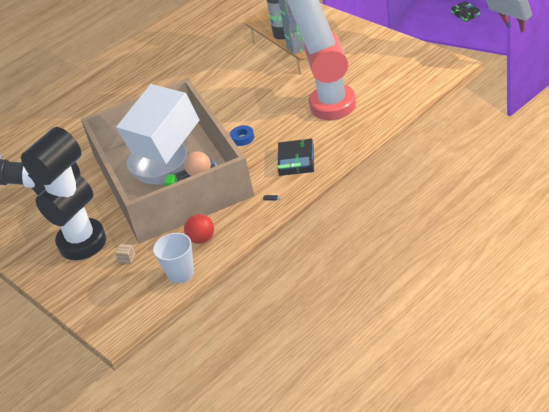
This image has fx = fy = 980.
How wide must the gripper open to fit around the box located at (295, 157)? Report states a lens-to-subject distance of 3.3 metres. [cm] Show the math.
Distance from the camera ≈ 330.0 cm (your figure)
Edges: (277, 159), (313, 155)
Span in the image = √((313 - 277)² + (159 - 155)²) = 36 px
Physical span = distance from the camera · span in the image / focal length = 330.0 · 36 / 980 = 12.1 cm
